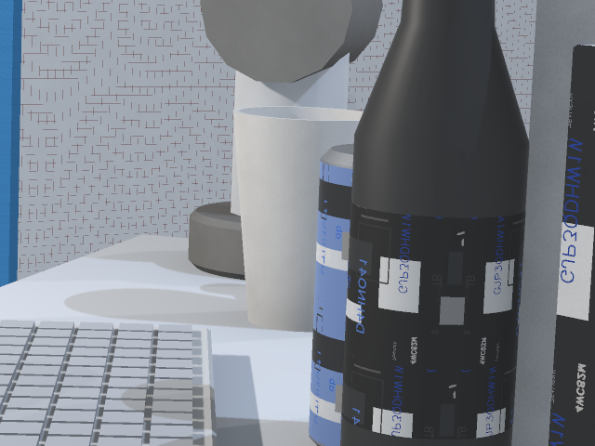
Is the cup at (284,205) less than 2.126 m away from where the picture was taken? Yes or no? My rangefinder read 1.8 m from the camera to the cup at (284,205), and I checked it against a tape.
Yes

